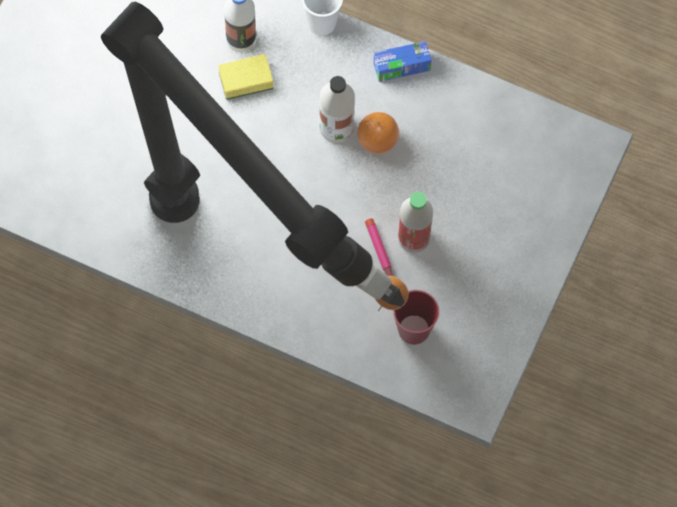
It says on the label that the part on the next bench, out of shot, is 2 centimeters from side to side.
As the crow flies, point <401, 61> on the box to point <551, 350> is 96 centimeters.
